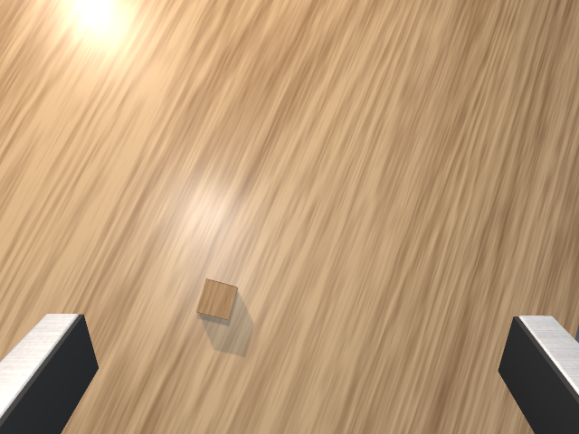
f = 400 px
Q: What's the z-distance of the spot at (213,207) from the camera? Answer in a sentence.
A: I'd say 406 mm.
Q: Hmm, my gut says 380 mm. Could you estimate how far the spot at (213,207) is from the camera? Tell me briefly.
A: Around 406 mm.
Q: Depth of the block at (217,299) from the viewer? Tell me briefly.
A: Around 365 mm.
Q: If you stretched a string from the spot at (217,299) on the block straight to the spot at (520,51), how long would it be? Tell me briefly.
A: Around 470 mm, point to point.
